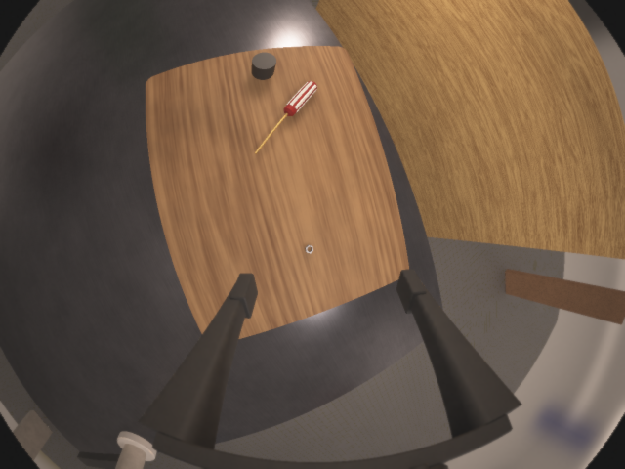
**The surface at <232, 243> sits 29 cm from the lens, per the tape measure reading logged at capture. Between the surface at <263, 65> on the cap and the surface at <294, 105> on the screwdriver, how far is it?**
8 cm.

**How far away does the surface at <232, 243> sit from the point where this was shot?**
29 cm.

